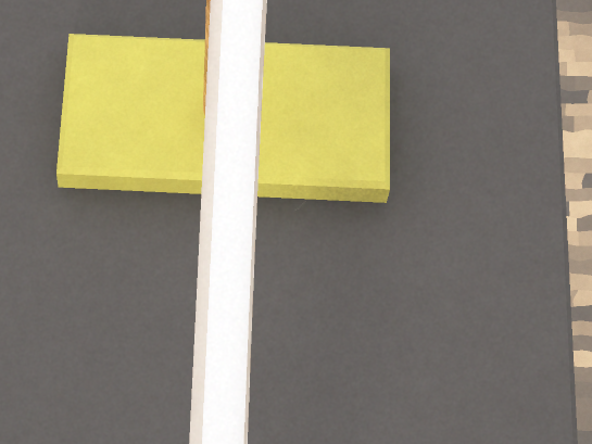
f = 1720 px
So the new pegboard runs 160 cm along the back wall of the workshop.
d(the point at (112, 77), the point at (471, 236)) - 13.7 cm
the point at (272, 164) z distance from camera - 59 cm
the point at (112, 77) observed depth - 60 cm
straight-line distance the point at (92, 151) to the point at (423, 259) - 11.9 cm
